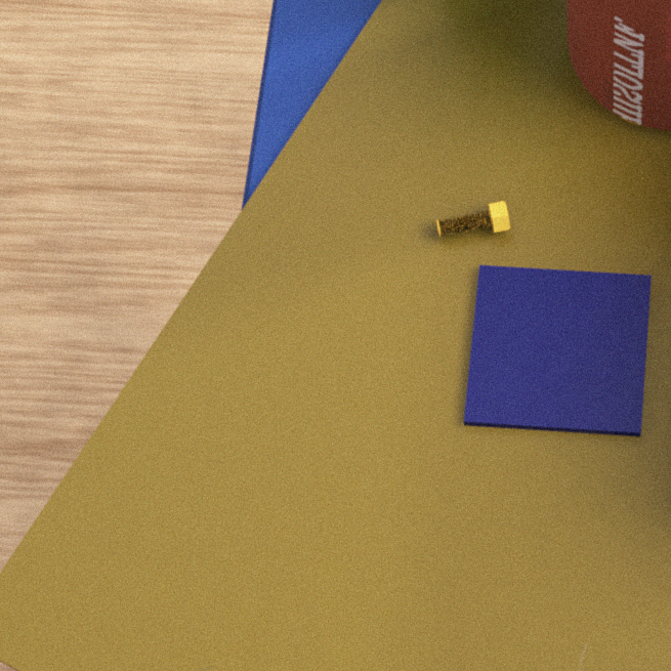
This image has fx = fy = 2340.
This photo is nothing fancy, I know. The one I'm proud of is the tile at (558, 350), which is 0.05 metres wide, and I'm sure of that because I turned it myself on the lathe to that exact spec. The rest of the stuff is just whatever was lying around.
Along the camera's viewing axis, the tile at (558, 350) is 0.671 metres out.
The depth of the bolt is 0.687 metres.
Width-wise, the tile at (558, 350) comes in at 0.05 metres.
